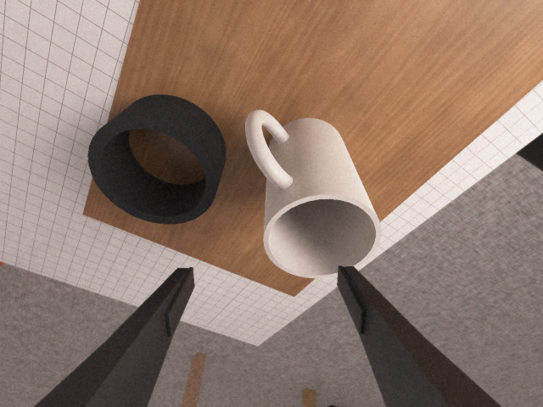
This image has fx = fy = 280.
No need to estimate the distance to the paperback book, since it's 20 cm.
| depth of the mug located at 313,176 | 15.6 cm |
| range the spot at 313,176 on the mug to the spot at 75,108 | 20.6 cm |
